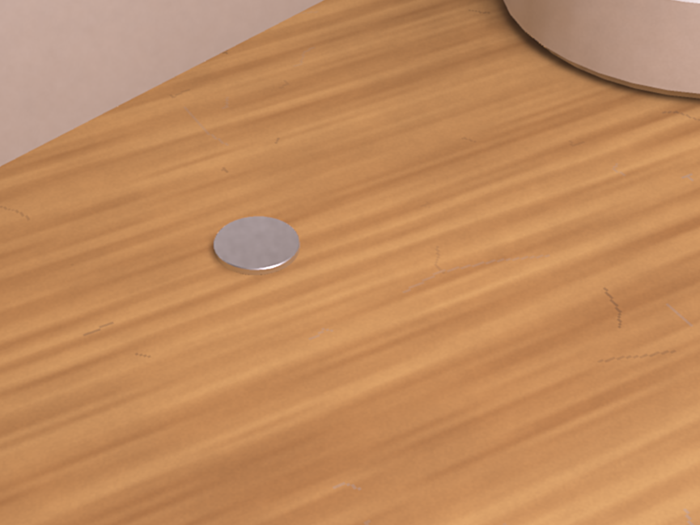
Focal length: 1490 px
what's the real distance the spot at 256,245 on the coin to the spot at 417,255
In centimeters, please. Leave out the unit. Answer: 3.8
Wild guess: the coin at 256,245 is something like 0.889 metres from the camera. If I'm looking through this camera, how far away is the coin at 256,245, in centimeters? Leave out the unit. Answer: 35.1
